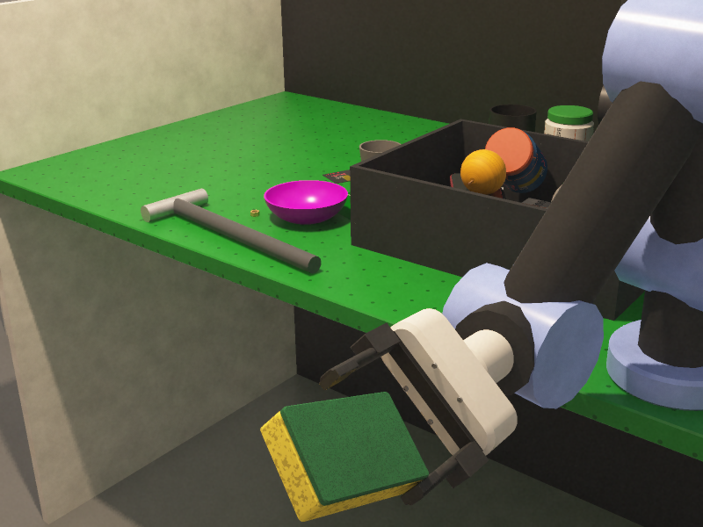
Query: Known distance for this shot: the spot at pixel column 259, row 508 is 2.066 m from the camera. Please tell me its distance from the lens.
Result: 2.066 m
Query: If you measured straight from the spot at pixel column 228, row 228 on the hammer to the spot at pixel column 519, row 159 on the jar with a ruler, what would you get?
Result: 0.449 m
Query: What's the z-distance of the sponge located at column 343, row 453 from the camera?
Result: 0.642 m
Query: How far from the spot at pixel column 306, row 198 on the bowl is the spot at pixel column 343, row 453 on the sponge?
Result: 0.908 m
